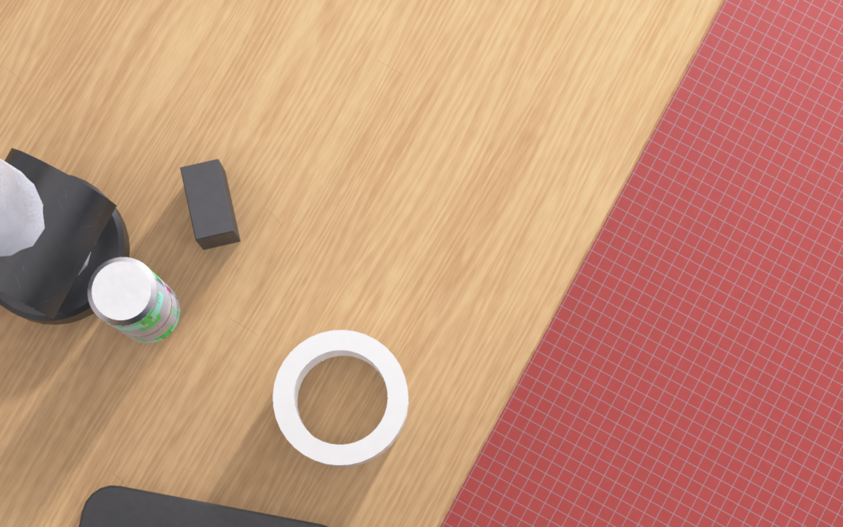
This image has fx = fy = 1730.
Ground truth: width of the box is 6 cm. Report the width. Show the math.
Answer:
Physical span = 6.0 cm (as stated)
There's nothing to calculate: the width is 6.0 cm.
